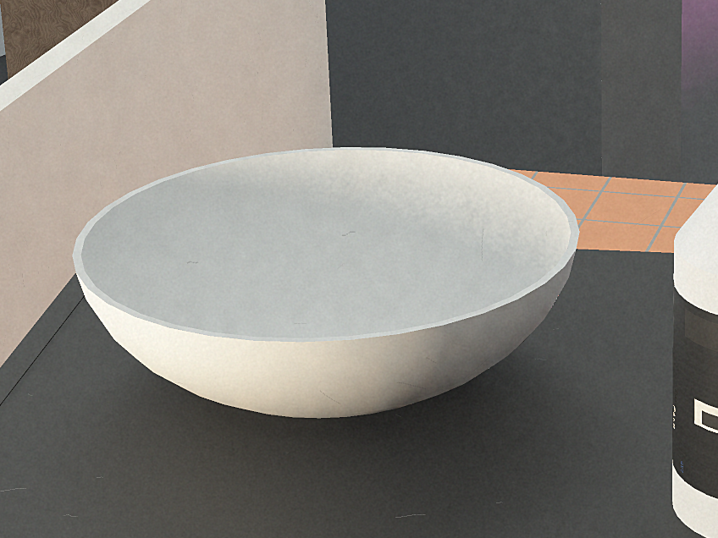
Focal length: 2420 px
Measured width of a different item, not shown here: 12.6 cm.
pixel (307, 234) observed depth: 92.6 cm
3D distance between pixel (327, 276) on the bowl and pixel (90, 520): 18.1 cm
